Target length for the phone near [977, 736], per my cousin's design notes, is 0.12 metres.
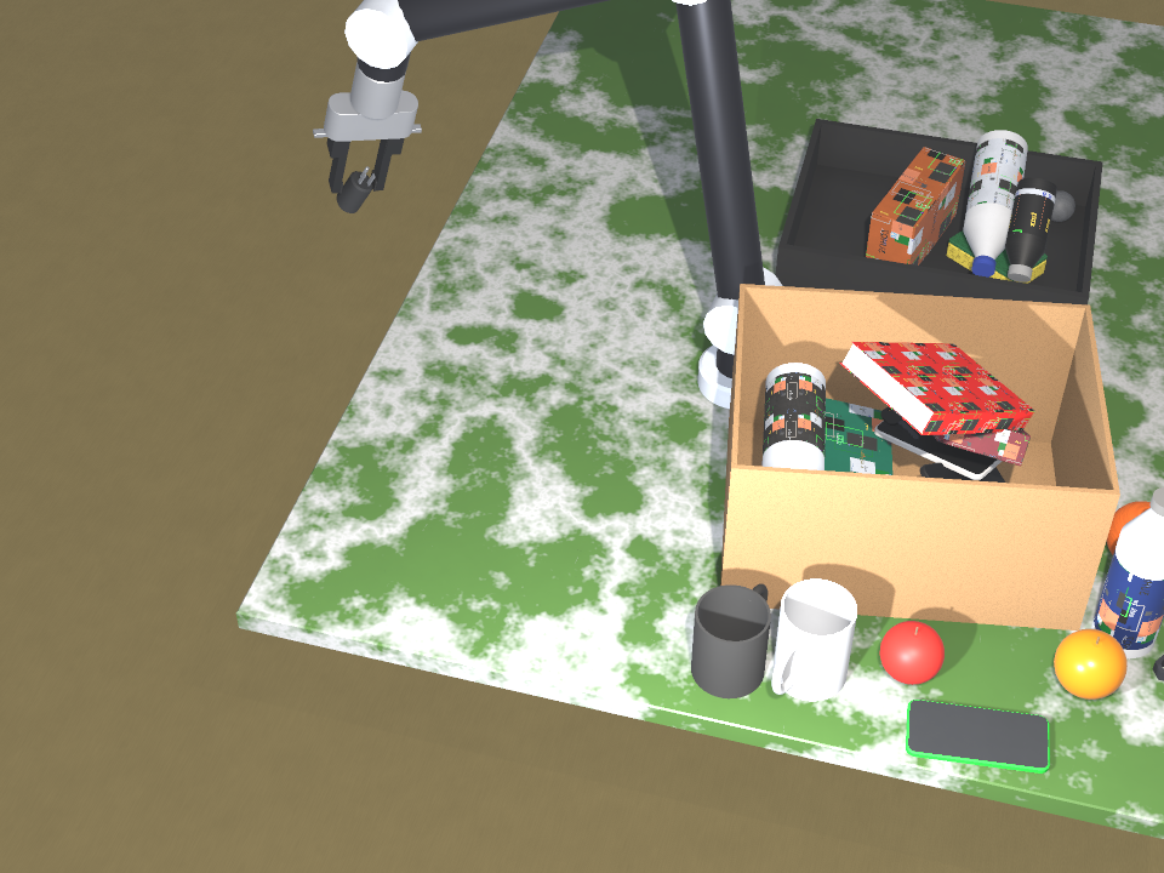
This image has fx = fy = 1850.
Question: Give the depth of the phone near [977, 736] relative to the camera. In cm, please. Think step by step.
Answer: Actual span ≈ 14.8 cm
Edge pixels: (907, 727), (1049, 745)
Apparent span = √((1049 − 907)² + (745 − 727)²) = 143 px
Depth = focal length × actual span ÷ apparent span = 1850 × 14.8 ÷ 143 = 191.5 cm
